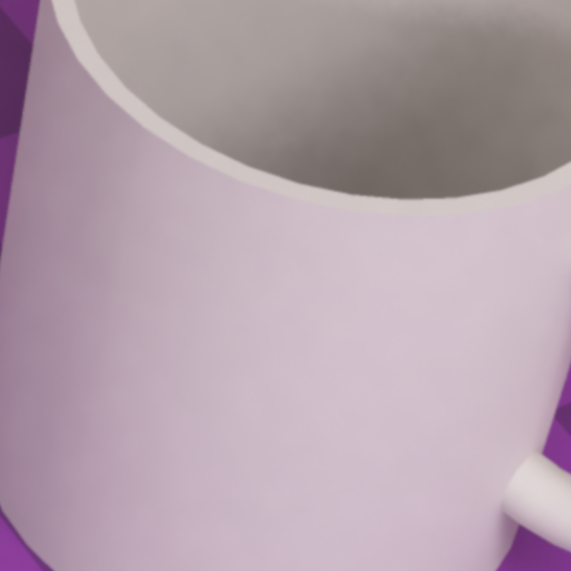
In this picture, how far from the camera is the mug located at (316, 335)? Around 46.9 centimetres.
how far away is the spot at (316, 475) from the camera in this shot Around 48.8 centimetres.
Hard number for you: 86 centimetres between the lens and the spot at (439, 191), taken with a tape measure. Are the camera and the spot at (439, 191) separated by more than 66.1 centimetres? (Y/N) Y.
